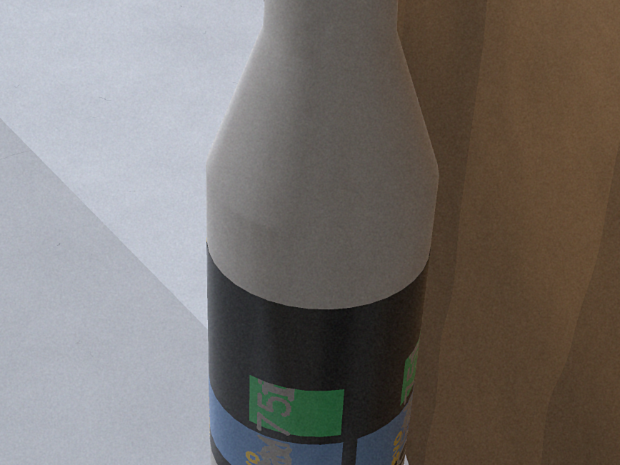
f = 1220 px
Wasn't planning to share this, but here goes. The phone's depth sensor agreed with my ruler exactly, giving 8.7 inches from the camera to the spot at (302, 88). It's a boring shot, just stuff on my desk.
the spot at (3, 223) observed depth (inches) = 16.1
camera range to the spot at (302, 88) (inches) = 8.7
